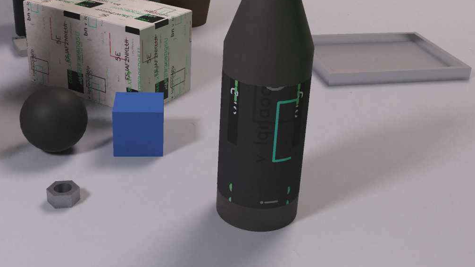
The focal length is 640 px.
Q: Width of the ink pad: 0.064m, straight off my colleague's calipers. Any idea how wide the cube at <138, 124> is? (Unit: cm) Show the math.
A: Depth ≈ 41.0 cm
Endpoints: (112, 124), (163, 124)
Size in pixels = 163 − 112 = 51 px
Physical size = depth × size in pixels / focal length = 41.0 × 51 / 640 = 3.3 cm
